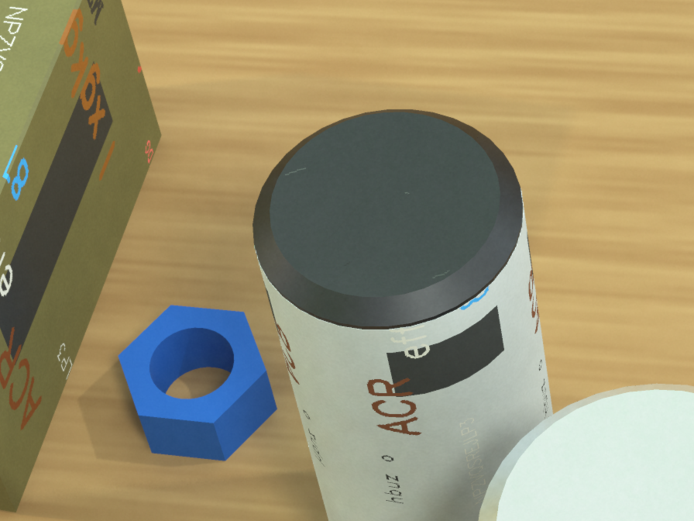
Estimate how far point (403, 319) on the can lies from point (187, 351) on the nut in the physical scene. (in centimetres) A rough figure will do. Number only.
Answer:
16
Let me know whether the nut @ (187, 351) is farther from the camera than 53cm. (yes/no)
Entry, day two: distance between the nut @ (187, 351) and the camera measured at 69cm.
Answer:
Yes.
